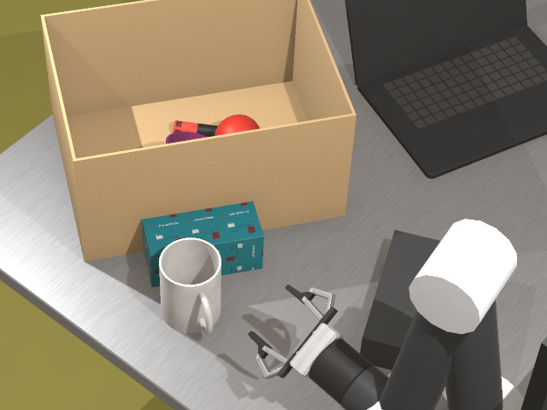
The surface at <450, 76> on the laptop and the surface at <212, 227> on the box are 0.55 m apart.
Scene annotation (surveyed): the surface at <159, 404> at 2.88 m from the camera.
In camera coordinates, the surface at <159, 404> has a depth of 2.88 m.
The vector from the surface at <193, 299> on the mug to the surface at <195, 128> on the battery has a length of 0.38 m.
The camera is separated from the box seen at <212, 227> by 2.05 m.
